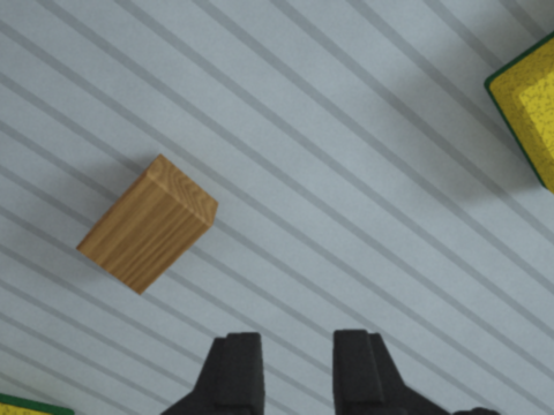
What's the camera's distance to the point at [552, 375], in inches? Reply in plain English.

Approximately 11.5 in.

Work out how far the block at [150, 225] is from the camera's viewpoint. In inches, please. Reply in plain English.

I'd say 8.5 in.

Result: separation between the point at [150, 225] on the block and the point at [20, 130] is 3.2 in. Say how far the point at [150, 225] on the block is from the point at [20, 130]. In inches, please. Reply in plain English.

Straight line: 3.2 in.

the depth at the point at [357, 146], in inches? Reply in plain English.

It's 9.2 in away.

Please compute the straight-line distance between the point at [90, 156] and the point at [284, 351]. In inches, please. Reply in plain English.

I get 6.3 in.

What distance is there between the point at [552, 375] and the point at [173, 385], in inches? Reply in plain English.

Straight line: 9.6 in.

